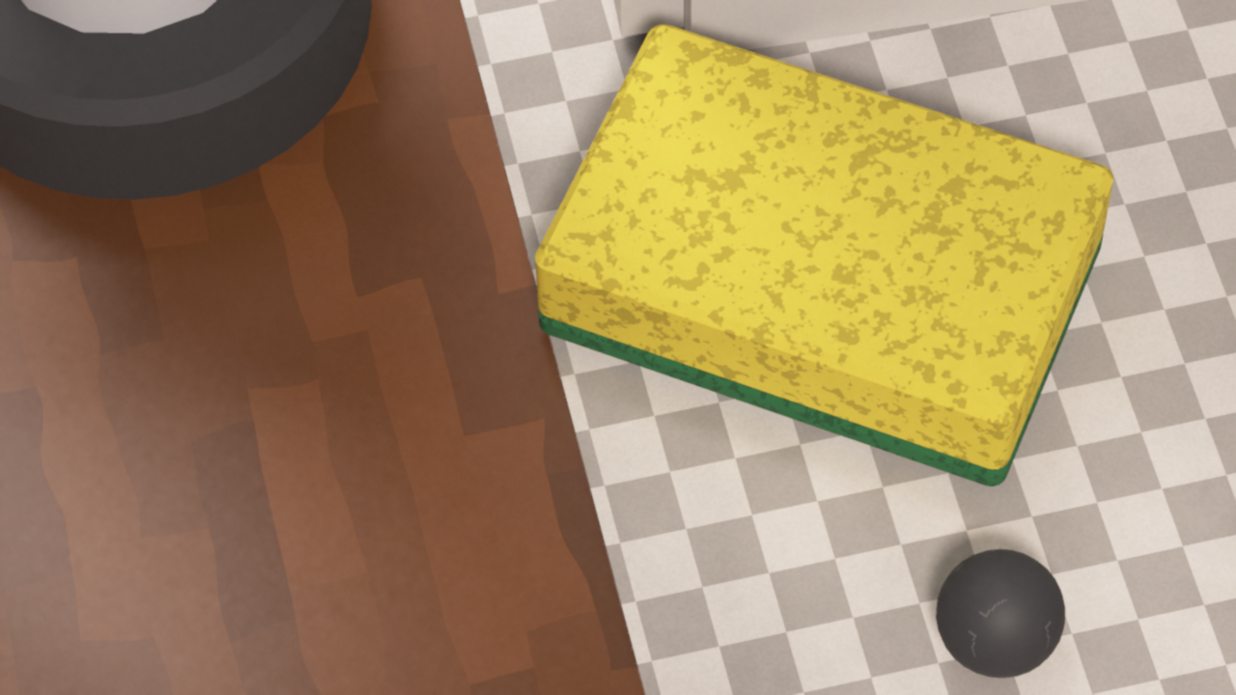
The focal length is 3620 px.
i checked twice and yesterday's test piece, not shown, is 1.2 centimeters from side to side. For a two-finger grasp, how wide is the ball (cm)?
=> about 2.5 centimeters
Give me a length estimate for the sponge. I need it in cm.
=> about 10.6 centimeters
